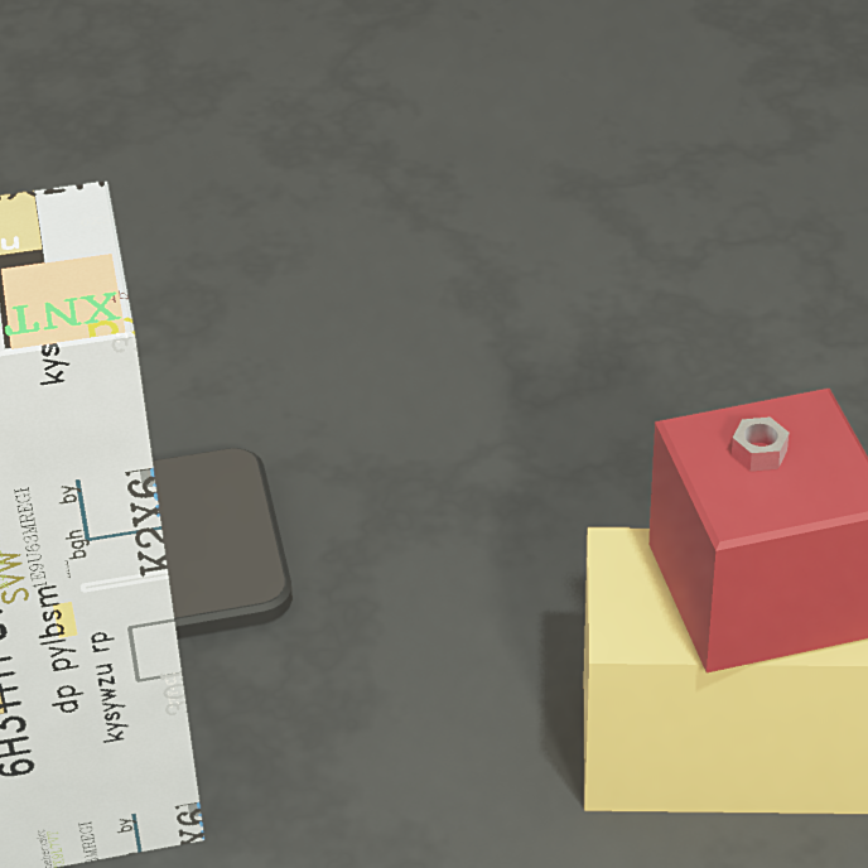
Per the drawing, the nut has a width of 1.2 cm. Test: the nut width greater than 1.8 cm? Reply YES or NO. NO
